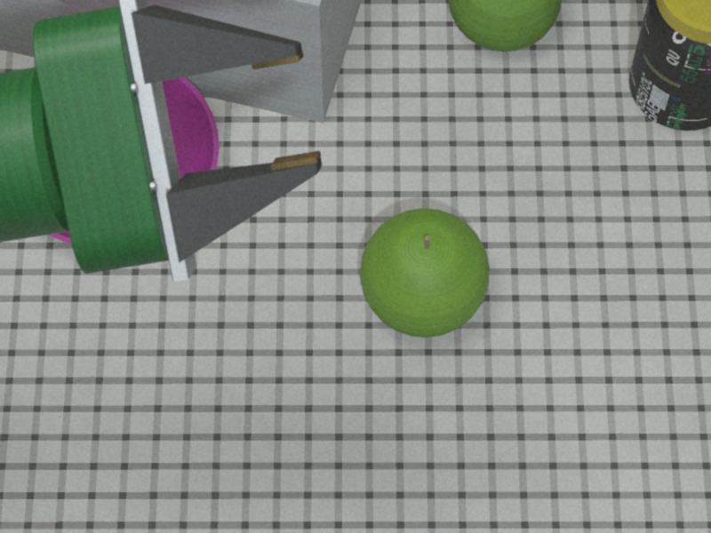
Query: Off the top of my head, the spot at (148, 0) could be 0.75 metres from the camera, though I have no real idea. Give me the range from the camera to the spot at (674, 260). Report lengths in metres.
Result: Approximately 0.996 metres.
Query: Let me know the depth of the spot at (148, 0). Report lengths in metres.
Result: Approximately 0.963 metres.
